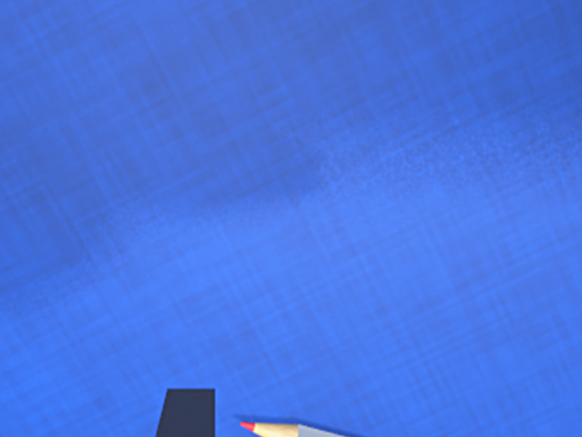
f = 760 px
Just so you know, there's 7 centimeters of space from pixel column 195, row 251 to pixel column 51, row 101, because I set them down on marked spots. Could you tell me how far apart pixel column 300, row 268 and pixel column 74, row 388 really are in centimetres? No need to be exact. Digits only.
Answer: 9
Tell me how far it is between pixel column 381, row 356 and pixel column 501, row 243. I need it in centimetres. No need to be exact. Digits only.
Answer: 6
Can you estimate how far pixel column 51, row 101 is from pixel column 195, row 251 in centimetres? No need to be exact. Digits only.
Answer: 7
